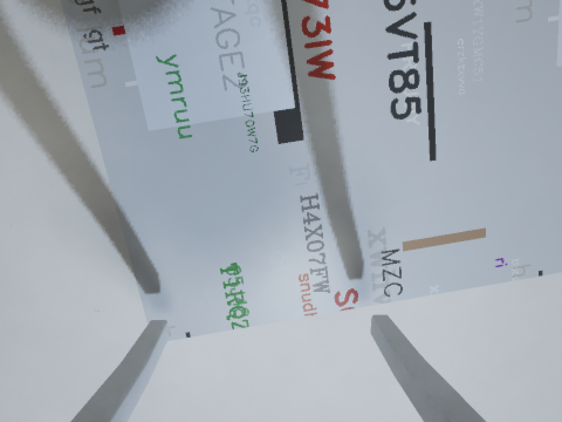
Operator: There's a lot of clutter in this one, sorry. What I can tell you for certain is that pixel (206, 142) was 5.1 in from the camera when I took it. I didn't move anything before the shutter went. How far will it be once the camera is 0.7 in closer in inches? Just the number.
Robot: 4.4
